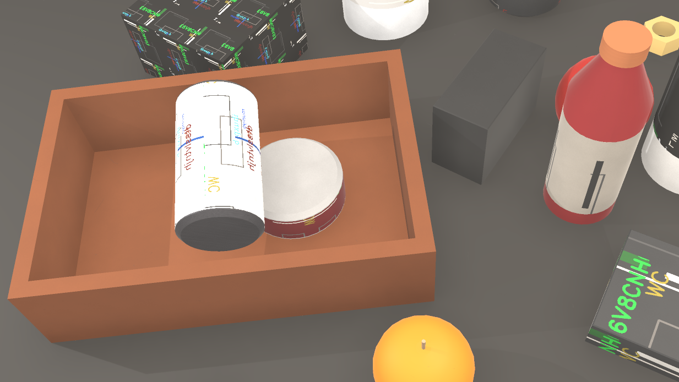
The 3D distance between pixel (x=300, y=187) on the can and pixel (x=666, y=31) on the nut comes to 39cm.
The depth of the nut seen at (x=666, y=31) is 69.7cm.
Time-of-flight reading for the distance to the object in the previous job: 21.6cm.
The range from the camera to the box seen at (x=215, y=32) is 64.9cm.
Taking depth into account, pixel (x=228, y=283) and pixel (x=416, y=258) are 13.4cm apart.
